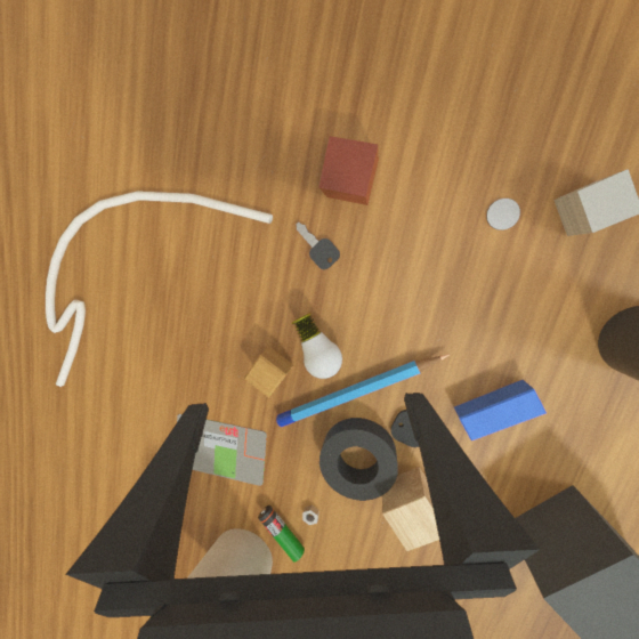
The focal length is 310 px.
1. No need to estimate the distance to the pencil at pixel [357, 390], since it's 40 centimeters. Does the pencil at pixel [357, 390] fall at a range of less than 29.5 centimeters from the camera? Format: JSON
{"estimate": false}
